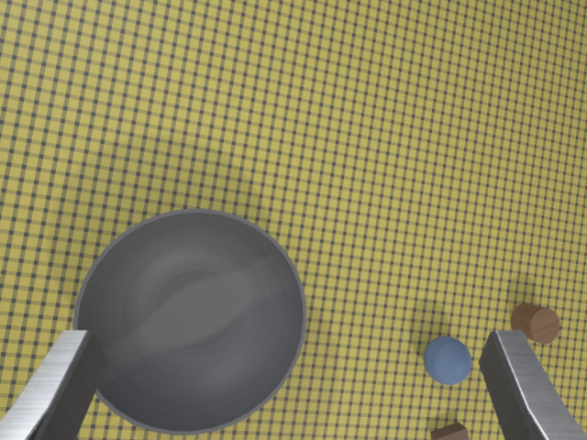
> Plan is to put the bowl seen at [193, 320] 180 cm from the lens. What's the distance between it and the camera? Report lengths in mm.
364 millimetres.
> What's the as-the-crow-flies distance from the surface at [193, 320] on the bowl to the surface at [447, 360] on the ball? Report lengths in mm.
221 millimetres.
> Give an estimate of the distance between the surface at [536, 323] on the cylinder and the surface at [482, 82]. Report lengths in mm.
242 millimetres.
